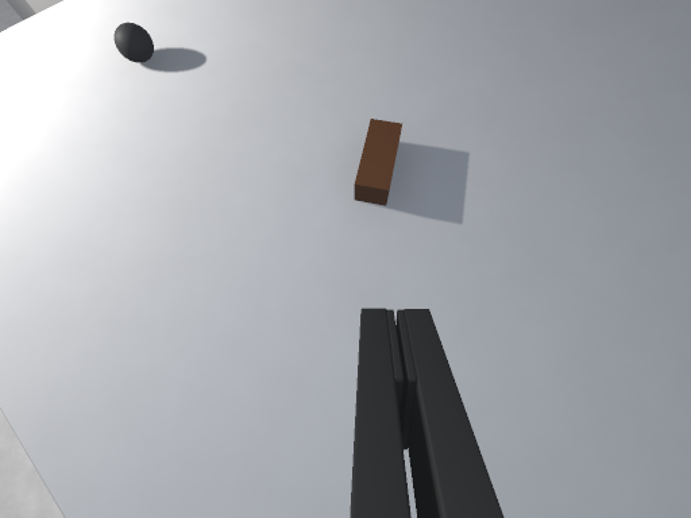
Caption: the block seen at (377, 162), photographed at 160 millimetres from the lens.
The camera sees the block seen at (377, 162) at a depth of 160 millimetres.
